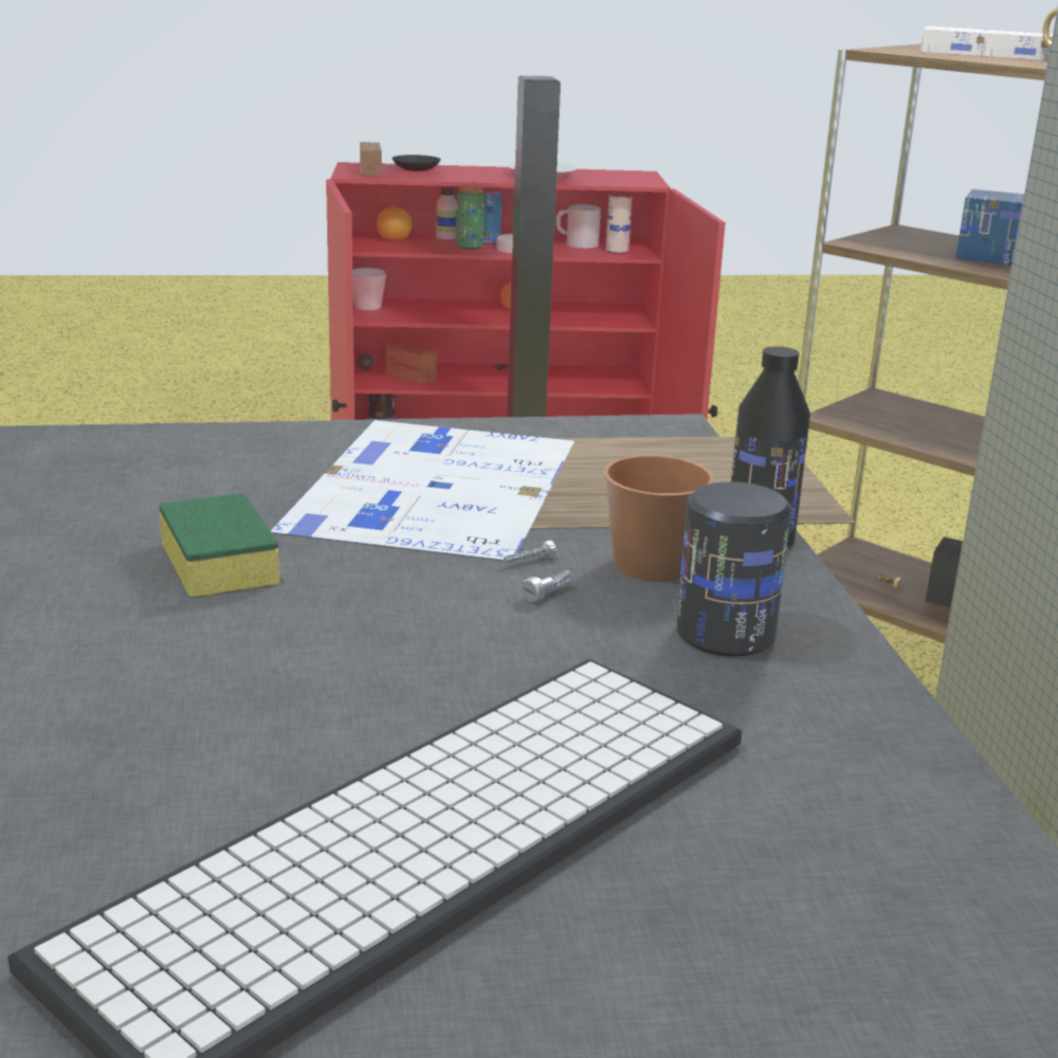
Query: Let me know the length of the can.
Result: 12.5 cm
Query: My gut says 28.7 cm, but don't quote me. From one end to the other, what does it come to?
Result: 12.5 cm
